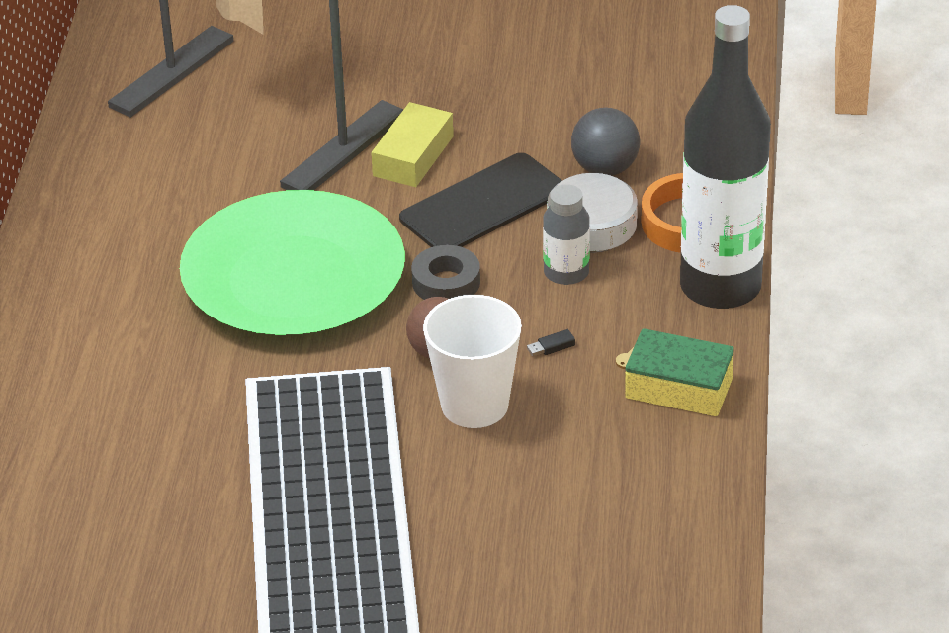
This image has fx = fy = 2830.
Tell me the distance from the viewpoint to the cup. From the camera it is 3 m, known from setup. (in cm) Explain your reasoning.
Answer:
Distance = 300.0 cm, as given
Answer: 300.0 cm
